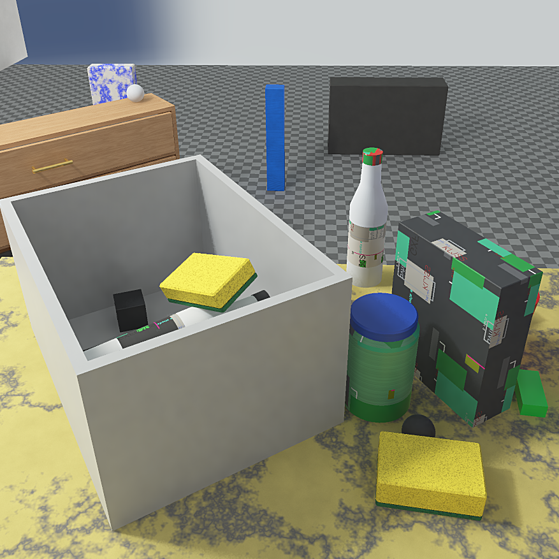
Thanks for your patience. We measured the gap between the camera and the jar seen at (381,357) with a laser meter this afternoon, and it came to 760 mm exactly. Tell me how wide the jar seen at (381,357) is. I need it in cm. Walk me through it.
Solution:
Distance from the camera = 76.0 cm (as stated)
Edge pixels: (348, 355), (415, 359)
Size in the image = √((415 - 348)² + (359 - 355)²) = 67 px
Focal length ≈ 630 px
Physical size = distance from the camera × size in the image / focal length = 76.0 × 67 / 630 = 8.1 cm
